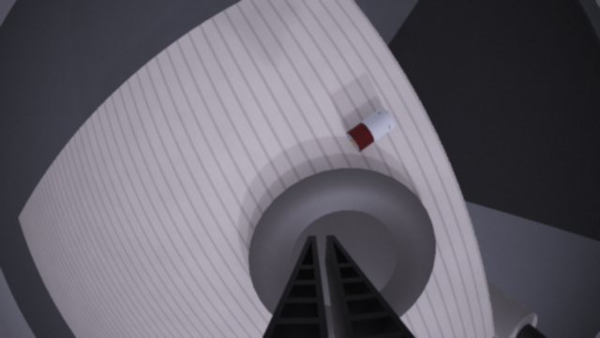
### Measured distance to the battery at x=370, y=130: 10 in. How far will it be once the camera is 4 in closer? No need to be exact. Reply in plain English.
That would be 6 in.

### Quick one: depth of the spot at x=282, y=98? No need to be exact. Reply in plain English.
The distance from the camera to the spot at x=282, y=98 is 11 in.

